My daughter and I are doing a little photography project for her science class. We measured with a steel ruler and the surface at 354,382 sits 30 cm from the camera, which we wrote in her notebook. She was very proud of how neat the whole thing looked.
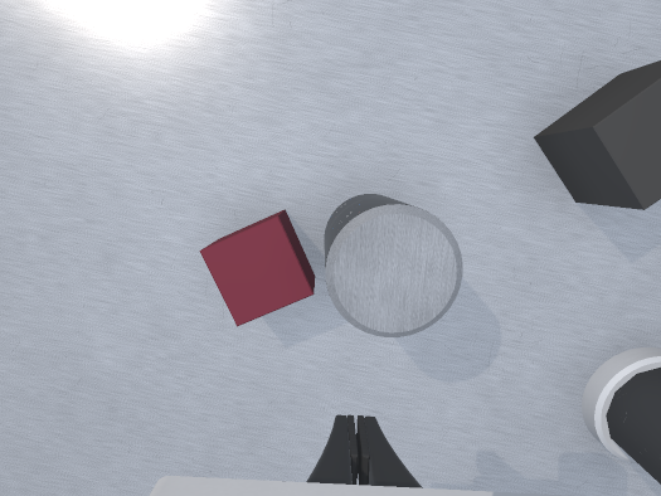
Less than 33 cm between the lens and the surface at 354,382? yes
